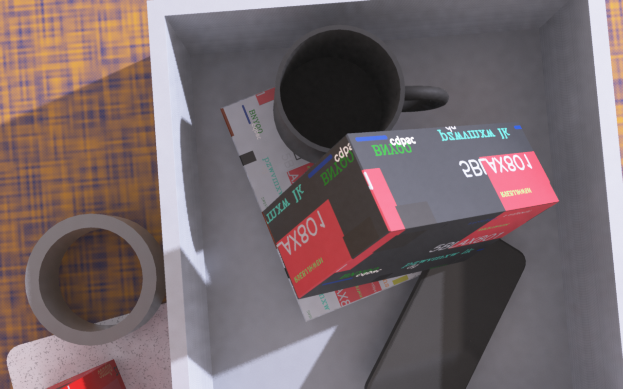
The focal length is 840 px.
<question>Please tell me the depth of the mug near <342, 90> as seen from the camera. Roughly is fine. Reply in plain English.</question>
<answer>In camera coordinates, the mug near <342, 90> has a depth of 0.63 m.</answer>
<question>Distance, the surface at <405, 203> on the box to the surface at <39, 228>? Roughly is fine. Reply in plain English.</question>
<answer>The distance from the surface at <405, 203> on the box to the surface at <39, 228> is 0.34 m.</answer>
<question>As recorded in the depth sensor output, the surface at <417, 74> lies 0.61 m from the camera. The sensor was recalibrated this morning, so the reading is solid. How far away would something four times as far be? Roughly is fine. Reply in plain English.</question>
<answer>Going by the figure you gave, it's 2.44 m.</answer>
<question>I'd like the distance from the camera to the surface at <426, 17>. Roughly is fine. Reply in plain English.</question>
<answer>The distance from the camera to the surface at <426, 17> is 0.56 m.</answer>
